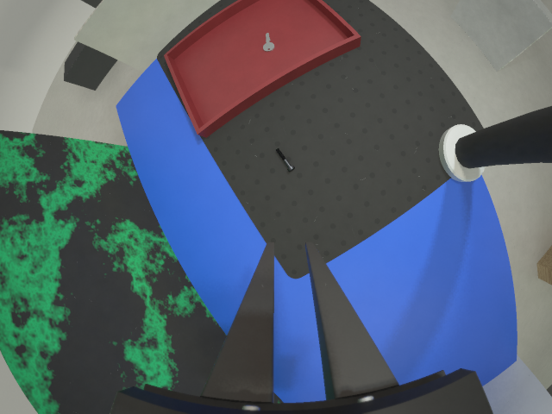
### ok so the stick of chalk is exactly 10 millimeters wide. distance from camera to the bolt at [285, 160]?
Roughly 330 millimeters.

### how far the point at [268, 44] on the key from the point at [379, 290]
They're about 462 millimeters apart.

